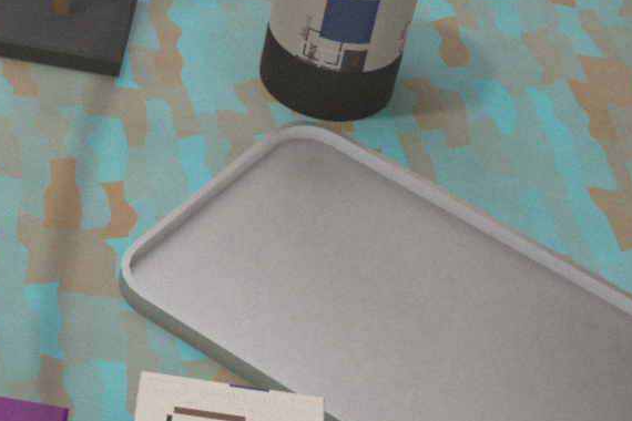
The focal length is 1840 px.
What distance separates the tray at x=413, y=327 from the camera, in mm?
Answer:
1032
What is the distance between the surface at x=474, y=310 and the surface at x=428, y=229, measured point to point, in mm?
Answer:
68
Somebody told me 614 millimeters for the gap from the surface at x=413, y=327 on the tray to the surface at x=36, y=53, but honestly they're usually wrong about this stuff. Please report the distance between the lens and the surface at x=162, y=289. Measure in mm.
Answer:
1019
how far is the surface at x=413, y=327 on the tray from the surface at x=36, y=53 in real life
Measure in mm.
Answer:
303
